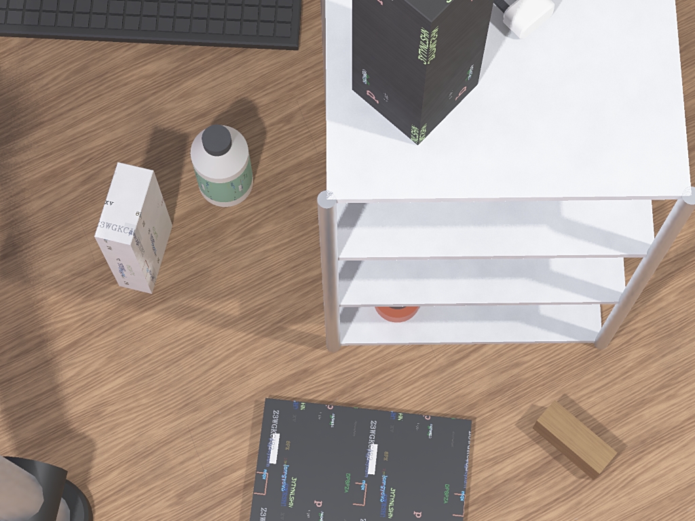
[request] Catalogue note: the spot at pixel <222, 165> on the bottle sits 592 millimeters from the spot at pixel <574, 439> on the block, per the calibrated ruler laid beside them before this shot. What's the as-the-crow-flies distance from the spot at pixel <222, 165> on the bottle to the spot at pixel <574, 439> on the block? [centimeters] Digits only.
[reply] 59.2
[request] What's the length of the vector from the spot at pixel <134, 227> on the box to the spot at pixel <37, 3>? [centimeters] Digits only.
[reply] 49.6
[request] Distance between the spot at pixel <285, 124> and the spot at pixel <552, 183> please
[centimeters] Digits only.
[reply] 72.9
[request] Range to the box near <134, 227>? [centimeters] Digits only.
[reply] 191.9
